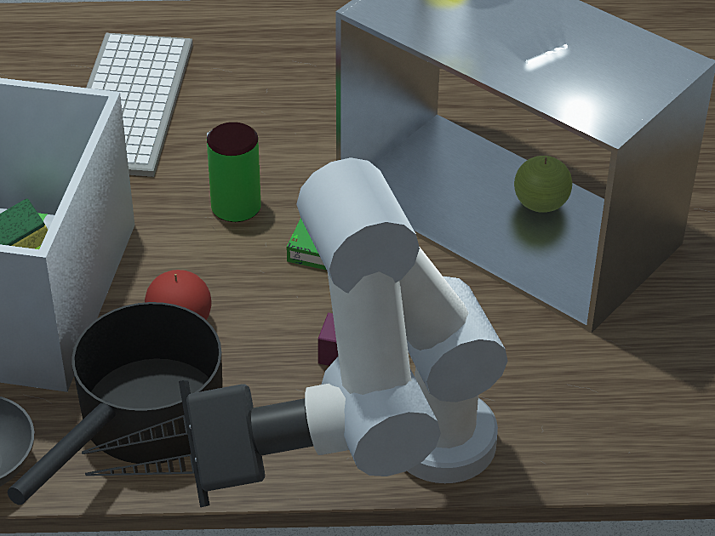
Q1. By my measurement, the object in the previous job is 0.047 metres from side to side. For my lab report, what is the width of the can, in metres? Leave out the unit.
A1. 0.06

